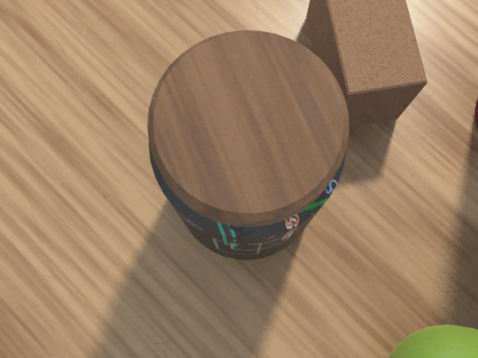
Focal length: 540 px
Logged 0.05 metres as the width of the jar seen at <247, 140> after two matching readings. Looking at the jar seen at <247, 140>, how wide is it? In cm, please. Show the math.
Actual size = 5.0 cm (given)
No estimate is needed, so the answer is 5.0 cm.
